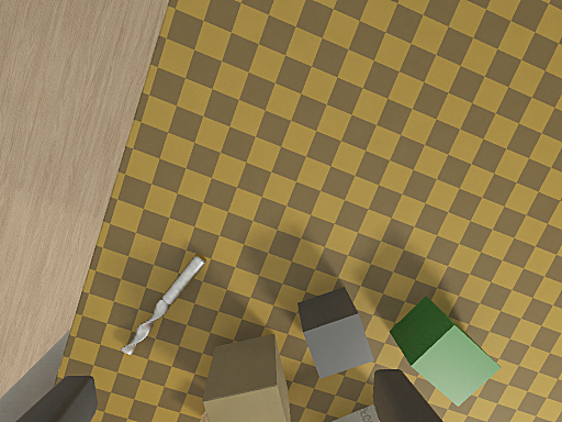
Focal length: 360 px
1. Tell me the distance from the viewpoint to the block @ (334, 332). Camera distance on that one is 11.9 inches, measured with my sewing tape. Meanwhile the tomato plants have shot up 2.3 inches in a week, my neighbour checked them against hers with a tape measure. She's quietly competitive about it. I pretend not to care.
11.9 inches
